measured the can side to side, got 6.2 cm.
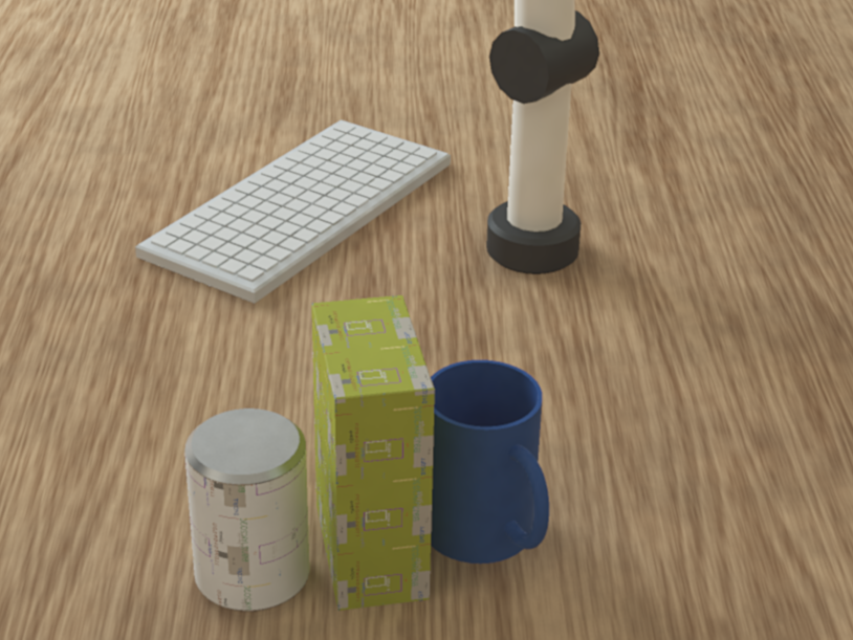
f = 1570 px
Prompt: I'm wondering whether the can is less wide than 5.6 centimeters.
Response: no

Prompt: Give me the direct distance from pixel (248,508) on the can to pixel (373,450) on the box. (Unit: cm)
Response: 7.3 centimeters

